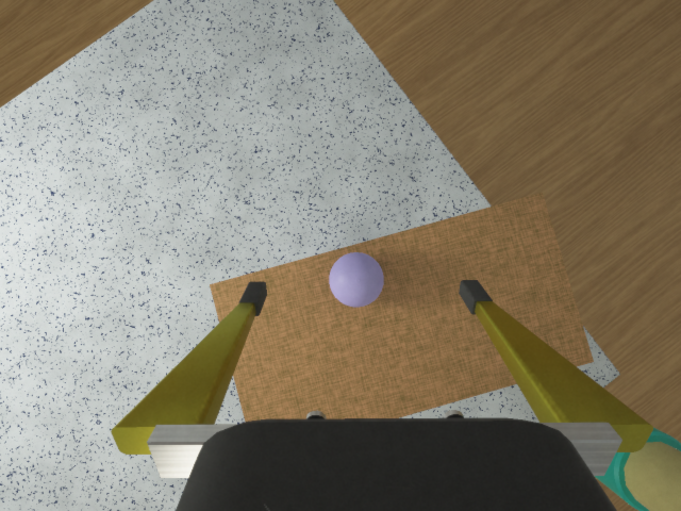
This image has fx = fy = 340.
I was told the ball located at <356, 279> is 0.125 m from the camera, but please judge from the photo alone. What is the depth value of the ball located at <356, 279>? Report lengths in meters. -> 0.339 m
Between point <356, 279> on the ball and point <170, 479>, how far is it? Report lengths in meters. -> 0.32 m
